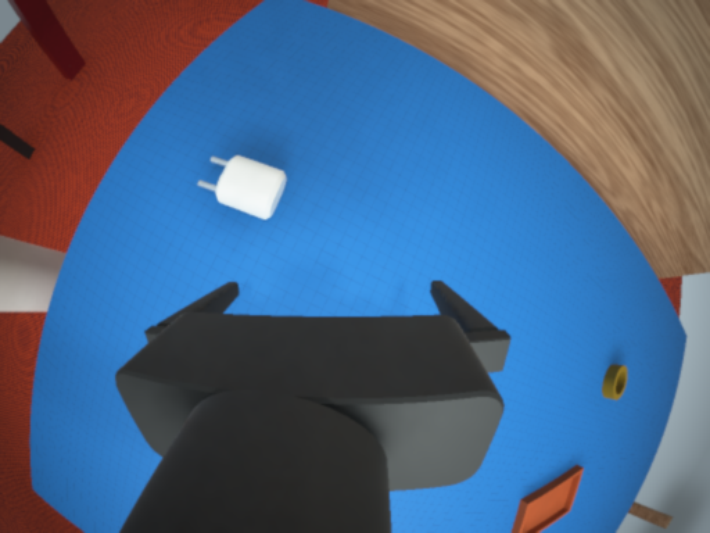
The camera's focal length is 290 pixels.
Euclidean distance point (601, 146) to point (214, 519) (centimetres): 64
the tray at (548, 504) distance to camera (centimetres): 22
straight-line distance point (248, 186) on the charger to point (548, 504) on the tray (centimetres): 47
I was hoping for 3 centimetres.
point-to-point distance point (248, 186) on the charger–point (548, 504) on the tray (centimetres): 47
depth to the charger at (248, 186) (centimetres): 16
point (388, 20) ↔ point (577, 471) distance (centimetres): 73
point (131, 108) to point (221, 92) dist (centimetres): 147
